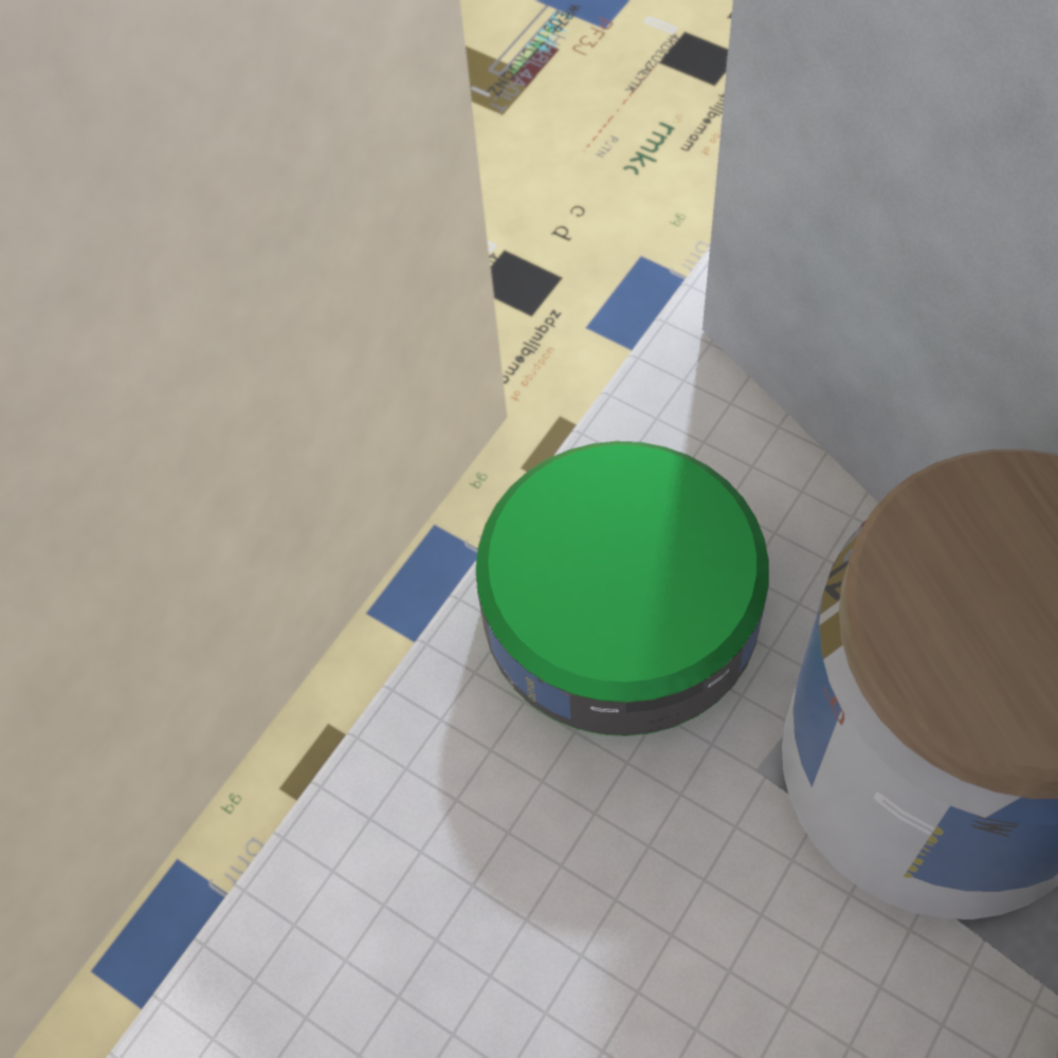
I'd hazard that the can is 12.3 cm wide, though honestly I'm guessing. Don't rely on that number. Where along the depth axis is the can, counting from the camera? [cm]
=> 40.2 cm
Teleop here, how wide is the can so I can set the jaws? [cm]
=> 8.3 cm
